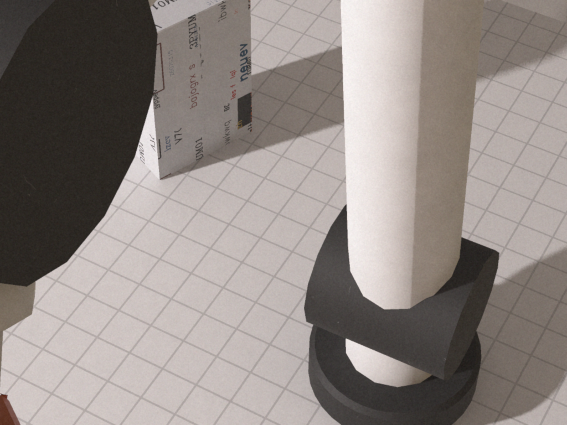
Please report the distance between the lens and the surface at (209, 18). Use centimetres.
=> 104.2 cm
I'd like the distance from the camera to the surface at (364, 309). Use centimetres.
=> 89.3 cm
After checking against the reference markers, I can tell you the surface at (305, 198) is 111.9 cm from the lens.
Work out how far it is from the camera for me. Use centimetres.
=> 111.9 cm
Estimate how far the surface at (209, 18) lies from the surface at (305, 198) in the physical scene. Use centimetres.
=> 17.4 cm
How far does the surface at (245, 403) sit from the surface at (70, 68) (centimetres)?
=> 64.2 cm
